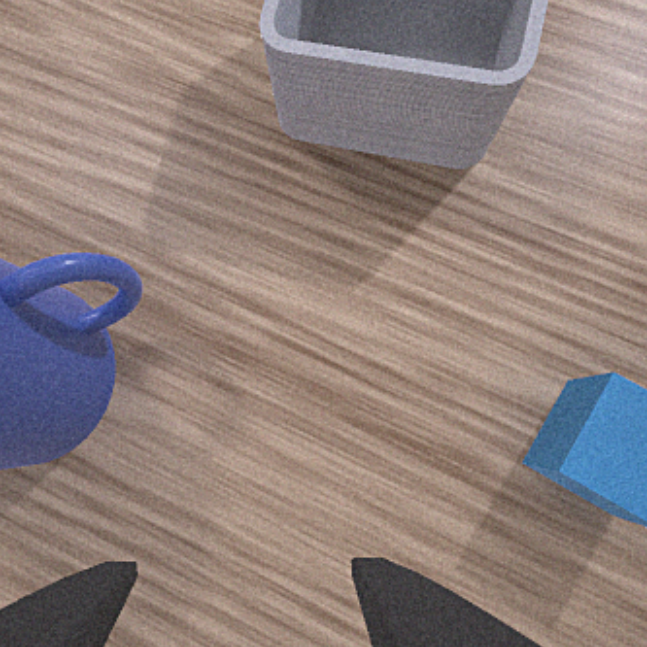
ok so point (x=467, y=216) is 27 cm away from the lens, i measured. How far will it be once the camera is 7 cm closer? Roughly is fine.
That would be 20 cm.

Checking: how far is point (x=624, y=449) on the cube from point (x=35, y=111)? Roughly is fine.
I get 32 cm.

